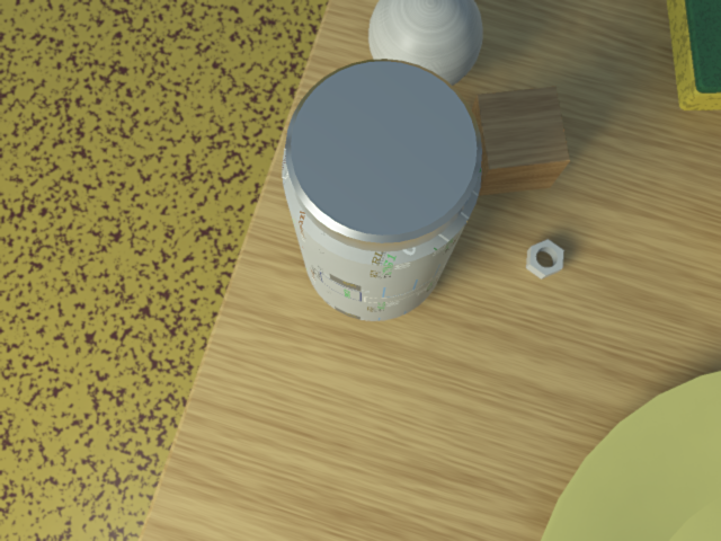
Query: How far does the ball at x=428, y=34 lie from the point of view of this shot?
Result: About 0.346 meters
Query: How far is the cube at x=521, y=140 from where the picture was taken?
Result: About 0.35 meters
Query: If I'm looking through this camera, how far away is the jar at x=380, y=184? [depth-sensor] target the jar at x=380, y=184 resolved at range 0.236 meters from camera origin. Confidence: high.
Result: 0.236 meters
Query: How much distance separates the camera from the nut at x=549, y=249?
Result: About 0.372 meters
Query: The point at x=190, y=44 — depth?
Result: About 1.41 meters
